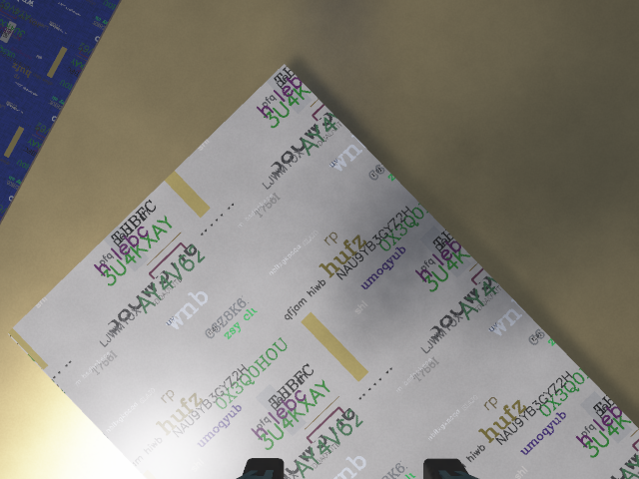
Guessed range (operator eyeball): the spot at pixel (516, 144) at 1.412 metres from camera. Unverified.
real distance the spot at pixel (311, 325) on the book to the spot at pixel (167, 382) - 0.065 metres.
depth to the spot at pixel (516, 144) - 0.216 metres.
